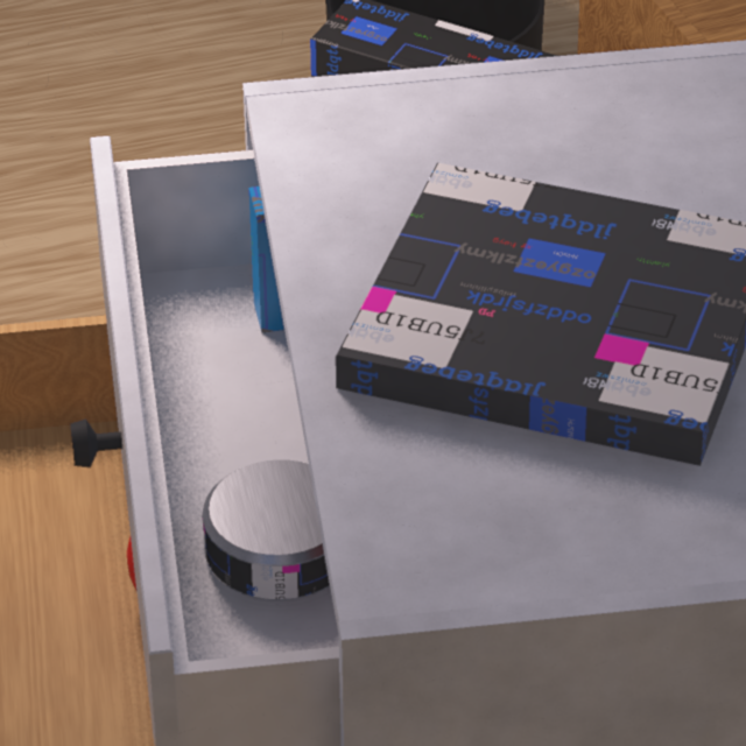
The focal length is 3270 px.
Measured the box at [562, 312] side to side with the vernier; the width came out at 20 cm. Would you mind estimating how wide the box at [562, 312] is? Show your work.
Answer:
Actual span = 20.0 cm (your figure)
No estimate is needed, so the answer is 20.0 cm.
